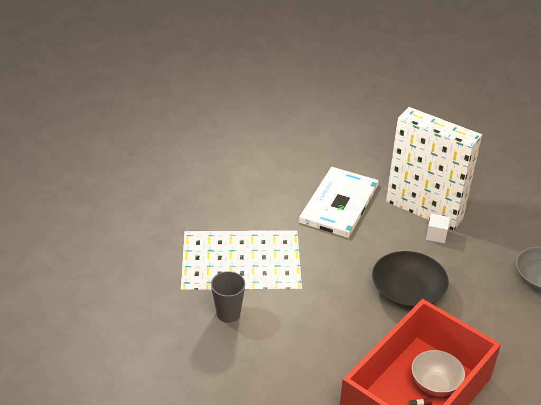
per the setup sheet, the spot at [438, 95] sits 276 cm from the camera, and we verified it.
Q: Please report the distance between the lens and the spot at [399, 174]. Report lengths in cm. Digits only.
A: 229
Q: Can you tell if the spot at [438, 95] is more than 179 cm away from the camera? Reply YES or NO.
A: YES
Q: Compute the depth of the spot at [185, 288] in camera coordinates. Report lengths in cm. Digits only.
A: 211
